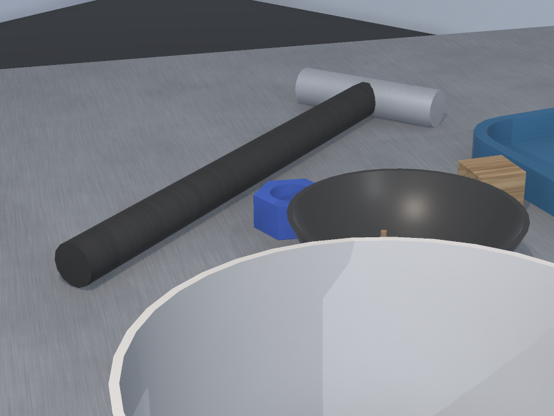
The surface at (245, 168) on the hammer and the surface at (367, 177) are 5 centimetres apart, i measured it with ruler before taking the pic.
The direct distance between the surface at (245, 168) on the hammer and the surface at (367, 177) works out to 5 centimetres.
